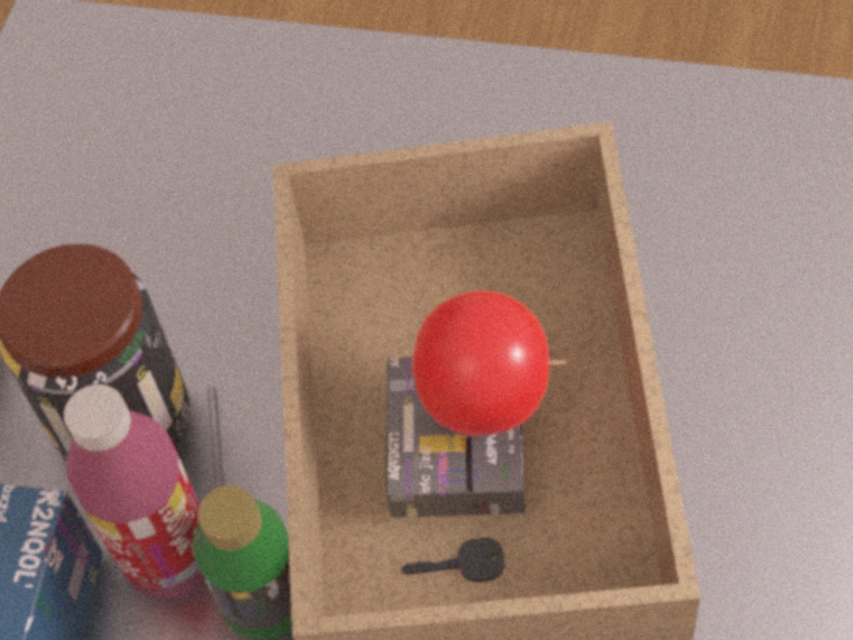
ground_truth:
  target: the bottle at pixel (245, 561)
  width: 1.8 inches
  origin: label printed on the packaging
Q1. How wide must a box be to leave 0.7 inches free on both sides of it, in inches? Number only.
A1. 3.2

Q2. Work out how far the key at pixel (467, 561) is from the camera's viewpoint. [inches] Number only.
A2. 34.1

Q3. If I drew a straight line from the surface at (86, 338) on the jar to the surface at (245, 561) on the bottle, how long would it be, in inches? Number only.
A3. 5.7

